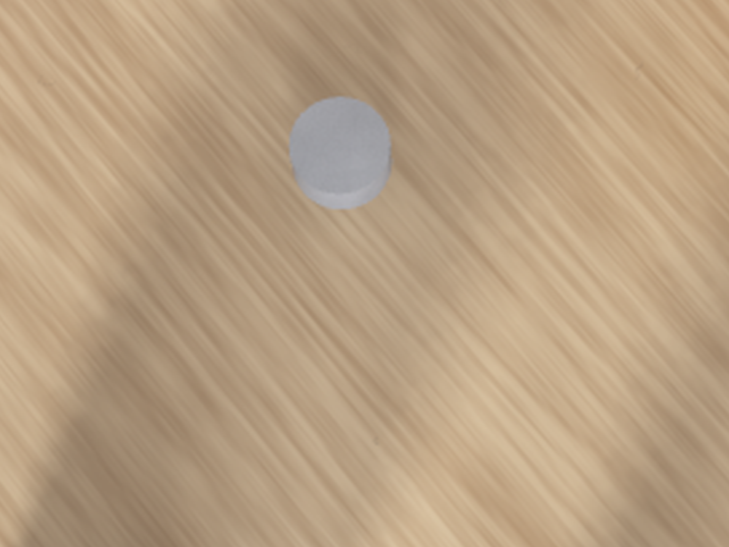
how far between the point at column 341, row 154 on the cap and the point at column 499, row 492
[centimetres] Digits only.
11.1
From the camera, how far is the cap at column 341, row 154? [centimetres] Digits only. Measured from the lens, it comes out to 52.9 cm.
52.9
